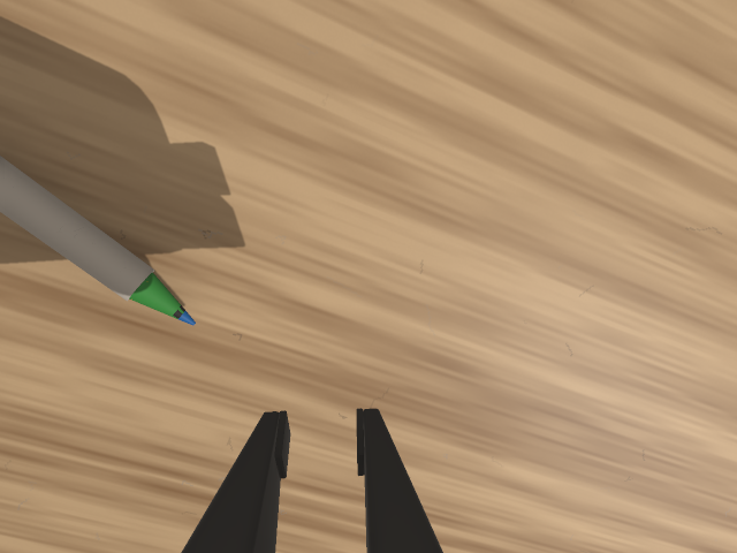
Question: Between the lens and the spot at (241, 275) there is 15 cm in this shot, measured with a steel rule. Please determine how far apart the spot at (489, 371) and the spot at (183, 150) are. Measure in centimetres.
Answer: 12.3 cm

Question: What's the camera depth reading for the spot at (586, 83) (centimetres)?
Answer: 13.9 cm from the camera.

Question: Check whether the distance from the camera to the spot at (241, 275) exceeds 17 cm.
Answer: No

